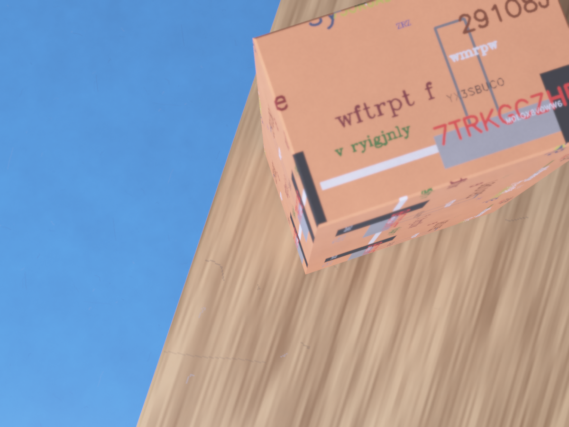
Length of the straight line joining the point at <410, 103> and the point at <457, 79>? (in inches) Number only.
0.6
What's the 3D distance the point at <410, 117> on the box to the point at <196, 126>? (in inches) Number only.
39.1
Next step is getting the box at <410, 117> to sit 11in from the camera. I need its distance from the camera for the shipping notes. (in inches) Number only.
11.4
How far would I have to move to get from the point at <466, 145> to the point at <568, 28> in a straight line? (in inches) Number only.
1.9
